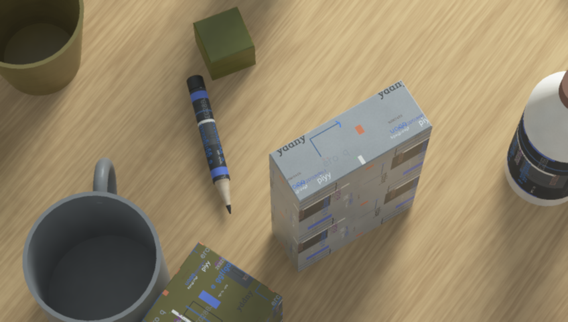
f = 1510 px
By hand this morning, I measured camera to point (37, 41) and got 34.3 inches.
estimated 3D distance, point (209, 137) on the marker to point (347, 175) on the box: 5.9 inches
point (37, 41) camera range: 34.3 inches
